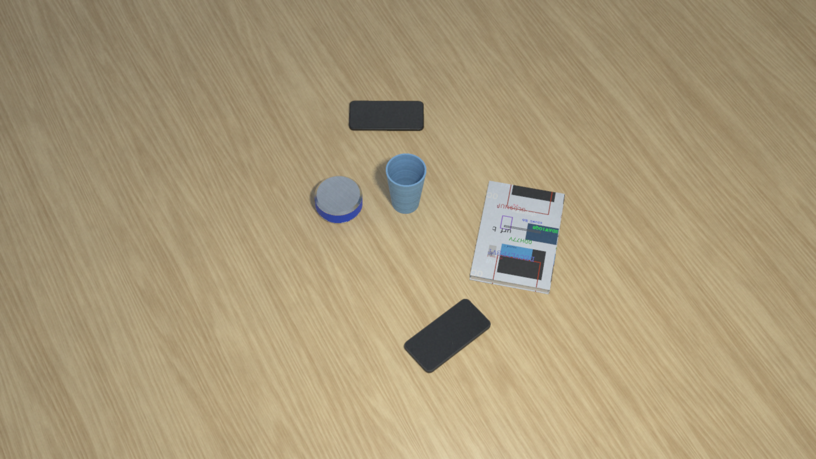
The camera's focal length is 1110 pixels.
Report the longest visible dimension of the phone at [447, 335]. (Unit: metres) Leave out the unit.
0.14
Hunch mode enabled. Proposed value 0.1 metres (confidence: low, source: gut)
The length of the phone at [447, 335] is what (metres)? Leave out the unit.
0.14
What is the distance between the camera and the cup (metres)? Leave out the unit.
1.98
